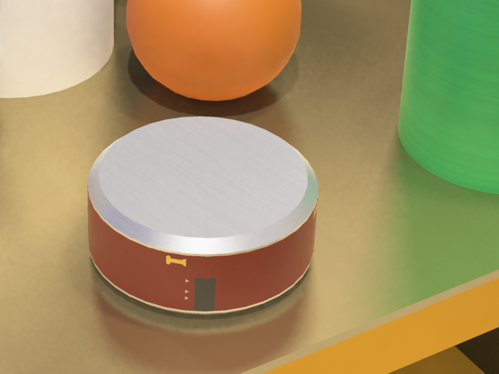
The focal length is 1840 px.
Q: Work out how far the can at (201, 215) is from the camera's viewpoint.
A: Approx. 656 millimeters
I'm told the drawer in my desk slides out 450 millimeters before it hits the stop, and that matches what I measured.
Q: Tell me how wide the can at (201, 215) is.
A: Approx. 83 millimeters
